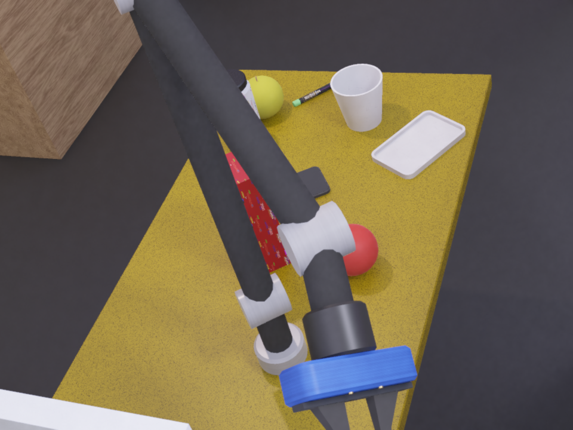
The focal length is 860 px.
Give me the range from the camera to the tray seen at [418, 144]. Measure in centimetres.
145.8cm

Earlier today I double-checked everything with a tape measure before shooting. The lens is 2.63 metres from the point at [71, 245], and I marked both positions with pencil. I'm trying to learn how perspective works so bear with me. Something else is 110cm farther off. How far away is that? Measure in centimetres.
373cm

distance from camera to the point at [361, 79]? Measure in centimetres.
152.7cm

